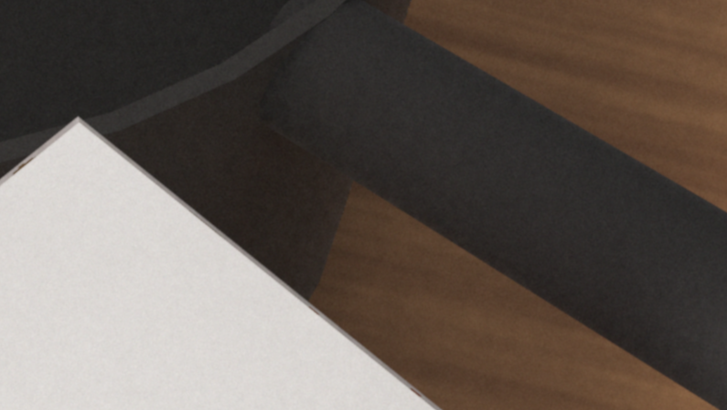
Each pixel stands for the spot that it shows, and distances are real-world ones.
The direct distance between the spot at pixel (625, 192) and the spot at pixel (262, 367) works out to 0.126 metres.
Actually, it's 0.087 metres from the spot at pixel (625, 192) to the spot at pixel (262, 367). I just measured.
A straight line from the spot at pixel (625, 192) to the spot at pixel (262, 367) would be 0.087 metres long.
